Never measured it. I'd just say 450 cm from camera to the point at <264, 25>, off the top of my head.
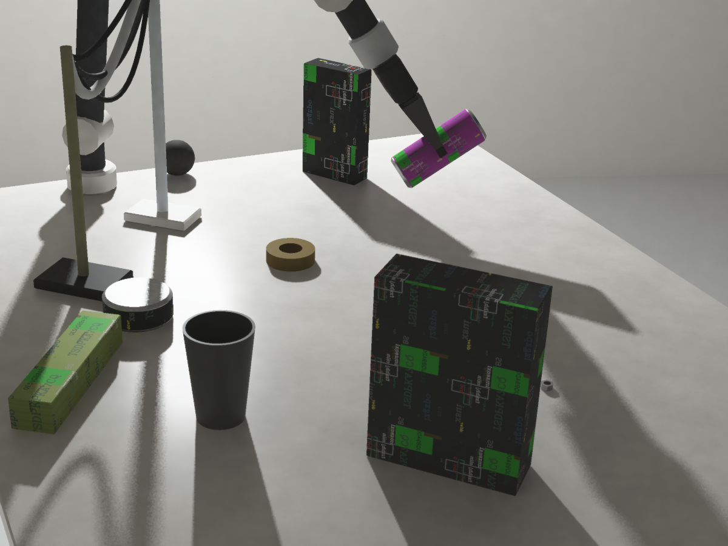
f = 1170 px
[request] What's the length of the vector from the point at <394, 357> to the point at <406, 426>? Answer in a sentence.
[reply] The point at <394, 357> and the point at <406, 426> are 7.8 cm apart.
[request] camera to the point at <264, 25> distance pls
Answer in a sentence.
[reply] The depth of the point at <264, 25> is 404.6 cm.
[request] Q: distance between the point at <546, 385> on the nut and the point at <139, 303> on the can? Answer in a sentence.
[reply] The segment joining the point at <546, 385> on the nut and the point at <139, 303> on the can has a length of 48.9 cm.
